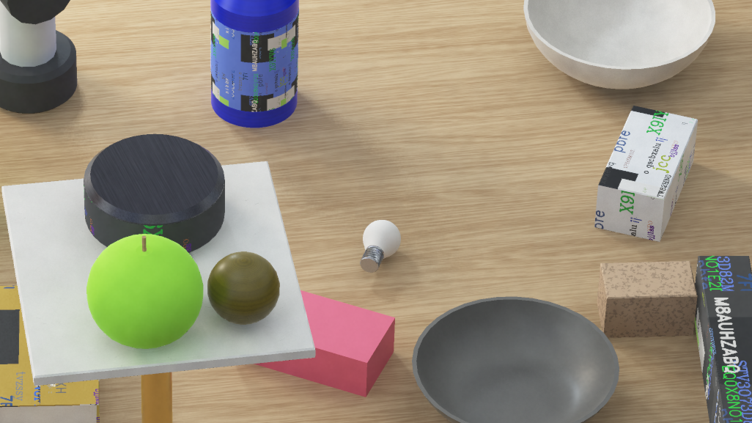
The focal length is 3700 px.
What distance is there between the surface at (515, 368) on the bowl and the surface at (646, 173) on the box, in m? Estimated: 0.2 metres.
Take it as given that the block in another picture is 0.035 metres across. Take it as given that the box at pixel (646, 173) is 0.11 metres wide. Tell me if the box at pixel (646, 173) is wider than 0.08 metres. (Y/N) Y
